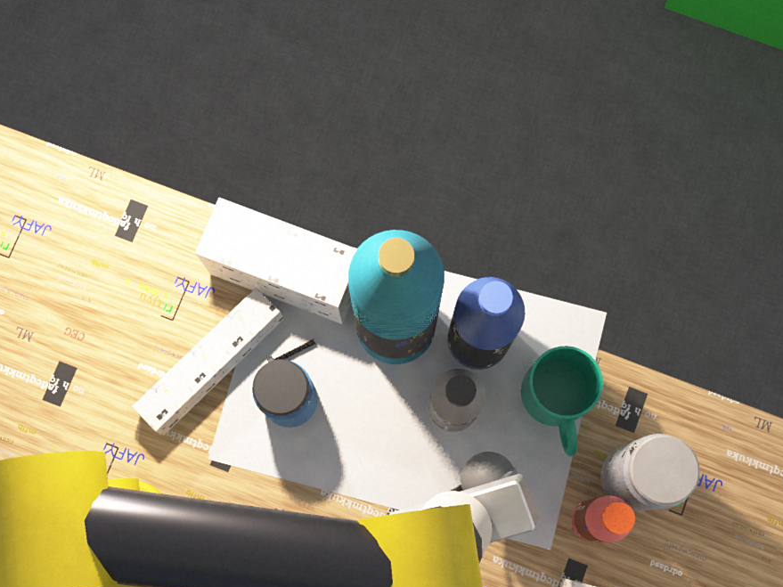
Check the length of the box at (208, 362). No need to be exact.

about 18 centimetres

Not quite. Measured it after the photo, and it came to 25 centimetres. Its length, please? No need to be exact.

25 centimetres

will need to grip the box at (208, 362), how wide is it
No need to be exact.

about 6 centimetres

